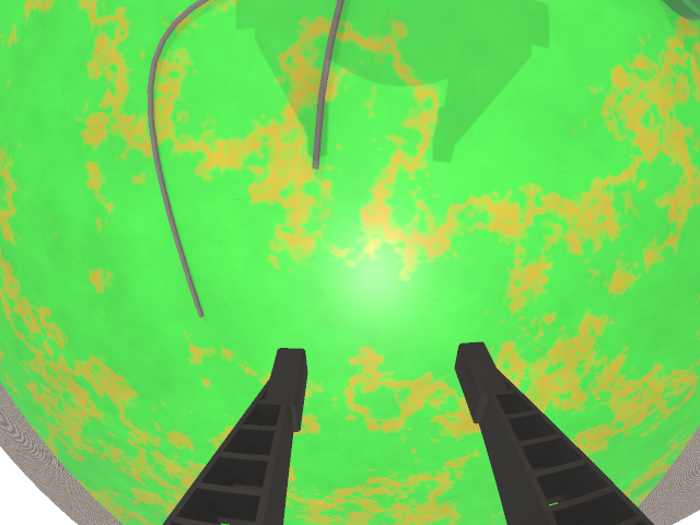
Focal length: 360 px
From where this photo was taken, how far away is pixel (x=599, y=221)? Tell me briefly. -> I'd estimate 0.192 m.
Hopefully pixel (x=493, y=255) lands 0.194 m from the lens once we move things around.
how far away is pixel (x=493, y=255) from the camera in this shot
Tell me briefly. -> 0.208 m.
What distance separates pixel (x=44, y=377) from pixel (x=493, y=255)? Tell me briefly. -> That's roughly 0.494 m.
